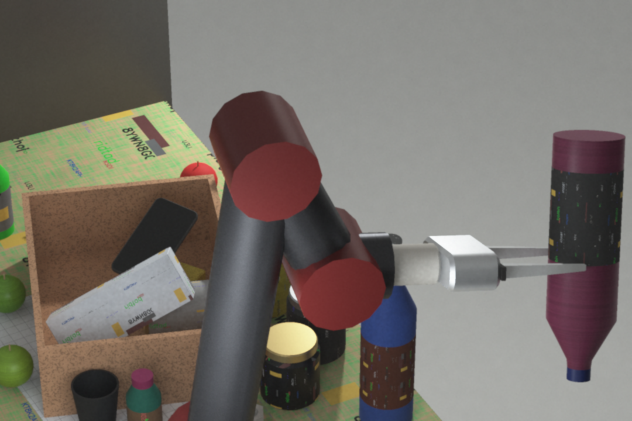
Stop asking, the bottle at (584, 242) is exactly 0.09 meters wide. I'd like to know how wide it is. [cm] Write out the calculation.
Real size ≈ 9.0 cm (given)
So the width is 9.0 cm.
